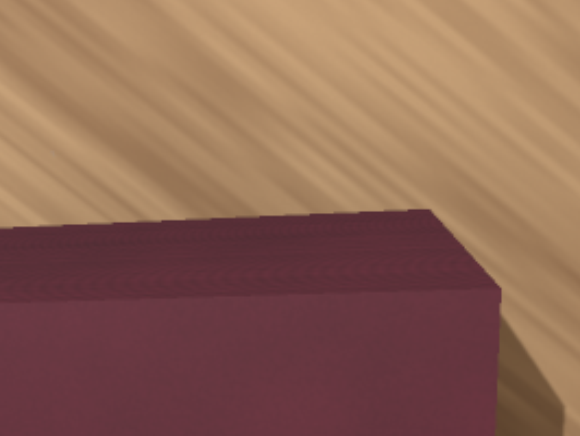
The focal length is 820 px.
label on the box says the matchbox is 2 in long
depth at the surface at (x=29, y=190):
6 in.
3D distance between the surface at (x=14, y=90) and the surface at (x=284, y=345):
3 in.
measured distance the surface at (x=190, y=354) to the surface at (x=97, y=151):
2 in.
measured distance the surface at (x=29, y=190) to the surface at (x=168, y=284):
2 in.
